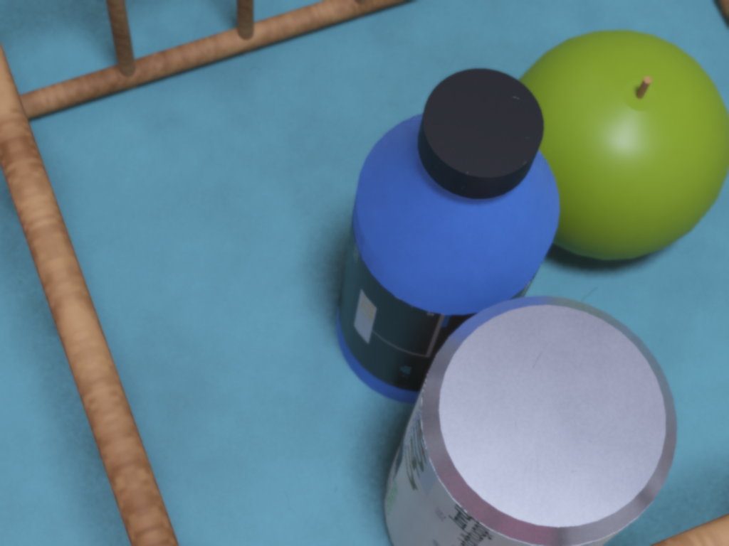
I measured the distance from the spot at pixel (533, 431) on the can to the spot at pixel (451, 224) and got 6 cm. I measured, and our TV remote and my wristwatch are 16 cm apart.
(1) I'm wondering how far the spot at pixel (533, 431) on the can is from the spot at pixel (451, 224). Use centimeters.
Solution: 6 cm
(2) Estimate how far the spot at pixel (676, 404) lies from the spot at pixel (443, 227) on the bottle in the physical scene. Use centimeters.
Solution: 17 cm
